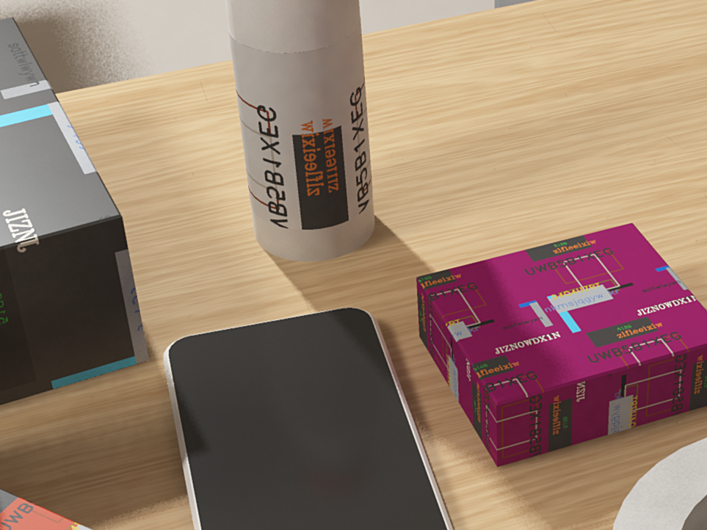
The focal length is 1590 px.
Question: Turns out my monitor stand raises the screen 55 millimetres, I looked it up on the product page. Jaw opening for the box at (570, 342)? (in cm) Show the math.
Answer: Distance ≈ 54.4 cm
Opposite edges: (443, 376), (698, 301)
Span in the image = sqrt((698 - 443)^2 + (376 - 301)^2) = 266 px
Physical span = distance * span in the image / focal length = 54.4 * 266 / 1590 = 9.1 cm
